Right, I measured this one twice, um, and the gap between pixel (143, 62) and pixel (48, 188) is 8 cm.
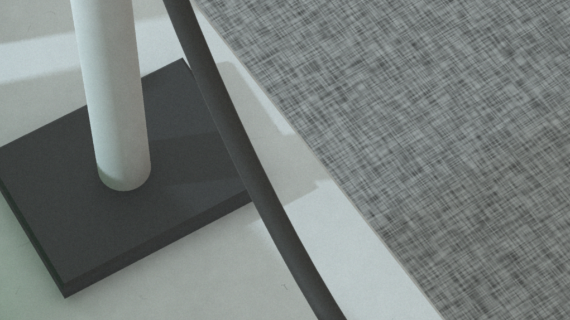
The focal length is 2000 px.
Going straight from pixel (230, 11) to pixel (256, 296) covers 80.5 cm.
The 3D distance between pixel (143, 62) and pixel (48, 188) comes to 8 cm.
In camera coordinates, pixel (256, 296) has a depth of 82.9 cm.
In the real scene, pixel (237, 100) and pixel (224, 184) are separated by 5 cm, point to point.
